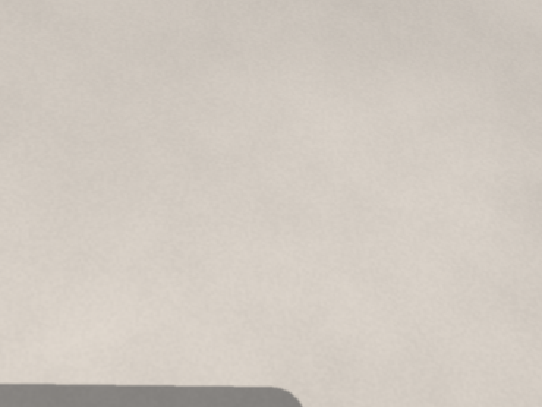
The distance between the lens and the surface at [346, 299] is 15.1 centimetres.
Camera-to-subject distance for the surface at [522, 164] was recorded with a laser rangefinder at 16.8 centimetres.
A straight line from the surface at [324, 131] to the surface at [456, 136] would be 2.5 centimetres long.
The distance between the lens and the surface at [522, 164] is 16.8 centimetres.
